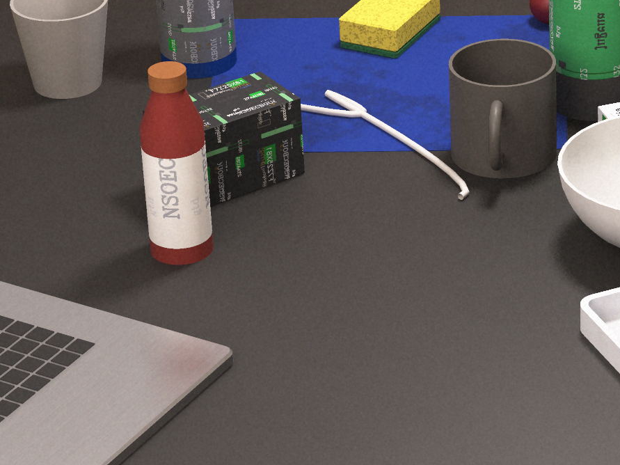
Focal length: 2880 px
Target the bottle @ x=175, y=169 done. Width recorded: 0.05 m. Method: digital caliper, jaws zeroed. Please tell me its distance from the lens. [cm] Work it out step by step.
Physical size: about 5.0 cm (as stated)
Edge pixels: (142, 165), (206, 160)
Apparent size = sqrt((206 - 142)^2 + (165 - 160)^2) = 64 px
Depth = focal length * physical size / apparent size = 2880 * 5.0 / 64 = 225.0 cm
